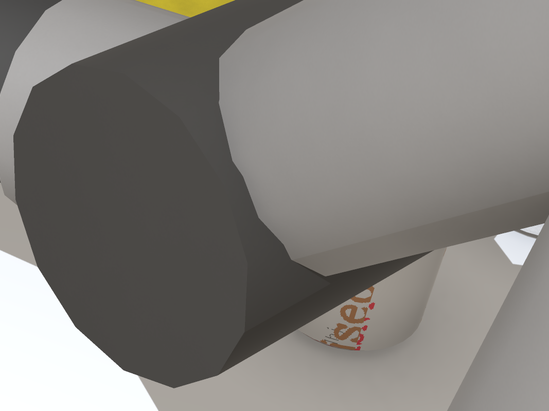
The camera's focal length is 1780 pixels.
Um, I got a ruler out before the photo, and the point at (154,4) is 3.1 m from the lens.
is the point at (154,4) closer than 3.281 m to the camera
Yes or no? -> Yes
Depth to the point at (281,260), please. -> 0.654 m.
